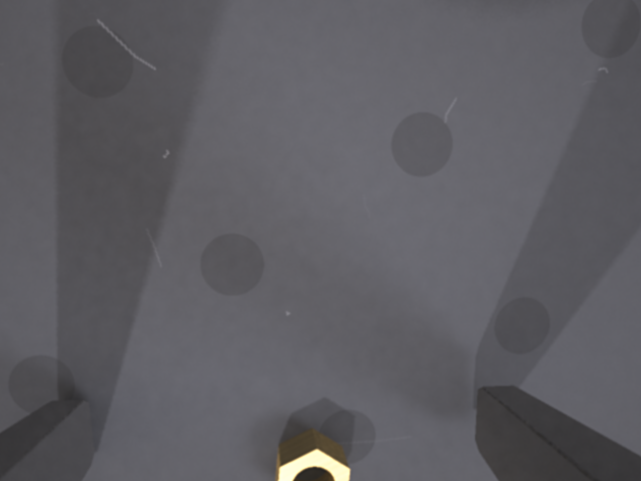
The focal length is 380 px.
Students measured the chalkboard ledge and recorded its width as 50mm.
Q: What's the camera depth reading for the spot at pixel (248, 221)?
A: That's 87mm.
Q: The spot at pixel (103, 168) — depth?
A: I'd say 80mm.
